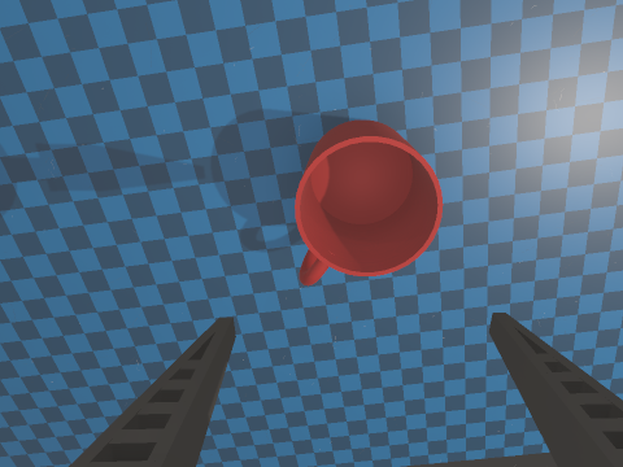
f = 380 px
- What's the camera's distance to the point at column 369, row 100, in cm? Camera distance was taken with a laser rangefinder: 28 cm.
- 28 cm
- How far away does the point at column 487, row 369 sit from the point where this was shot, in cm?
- 36.7 cm
